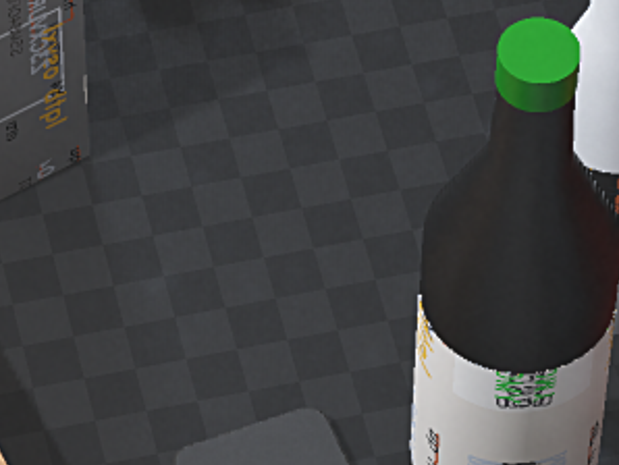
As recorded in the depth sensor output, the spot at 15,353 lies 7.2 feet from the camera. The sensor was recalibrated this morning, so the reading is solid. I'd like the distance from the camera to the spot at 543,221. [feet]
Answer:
6.3
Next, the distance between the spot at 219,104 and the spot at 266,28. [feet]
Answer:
0.2
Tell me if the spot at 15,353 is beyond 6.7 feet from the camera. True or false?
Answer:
True.
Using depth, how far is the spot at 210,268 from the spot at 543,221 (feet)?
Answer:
1.1
